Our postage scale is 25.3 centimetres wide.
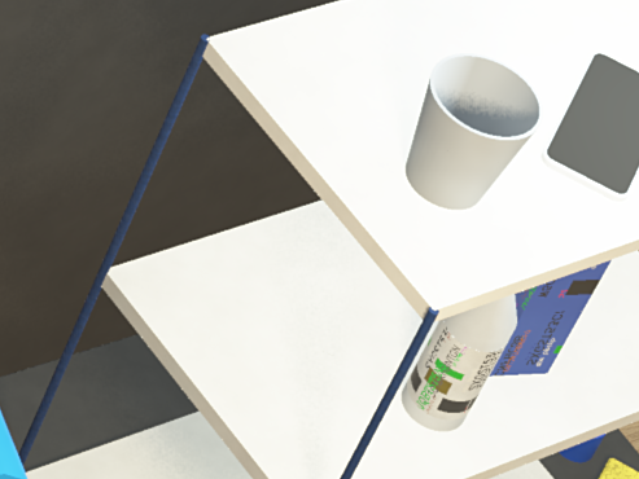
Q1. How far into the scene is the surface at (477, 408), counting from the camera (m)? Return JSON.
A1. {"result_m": 3.24}

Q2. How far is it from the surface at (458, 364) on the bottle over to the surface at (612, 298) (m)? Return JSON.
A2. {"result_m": 0.28}

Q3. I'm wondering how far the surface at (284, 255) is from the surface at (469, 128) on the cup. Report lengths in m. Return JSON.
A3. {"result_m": 0.42}

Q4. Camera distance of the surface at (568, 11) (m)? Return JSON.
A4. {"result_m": 3.2}

